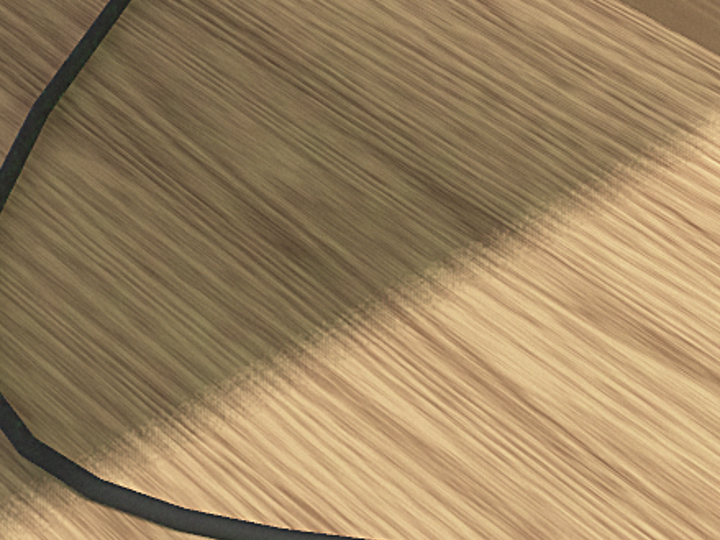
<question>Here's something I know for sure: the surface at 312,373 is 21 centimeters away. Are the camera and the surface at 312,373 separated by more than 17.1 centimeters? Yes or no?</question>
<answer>Yes.</answer>
